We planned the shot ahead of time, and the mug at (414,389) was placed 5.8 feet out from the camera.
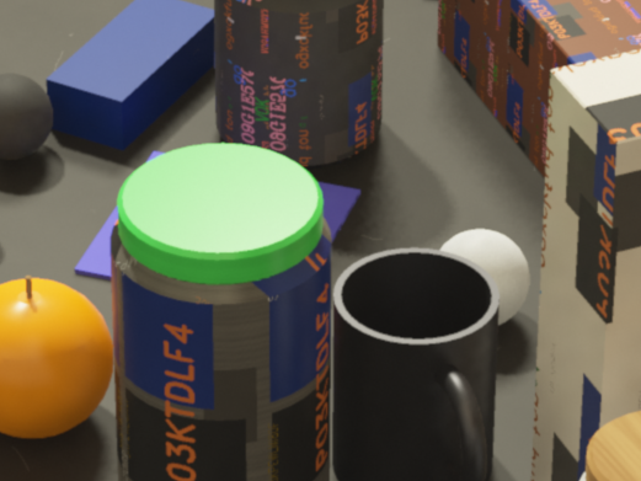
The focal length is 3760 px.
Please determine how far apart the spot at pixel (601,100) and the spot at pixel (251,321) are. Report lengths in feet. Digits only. 0.6
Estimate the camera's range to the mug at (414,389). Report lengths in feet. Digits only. 5.8
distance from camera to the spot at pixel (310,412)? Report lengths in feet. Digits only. 5.7
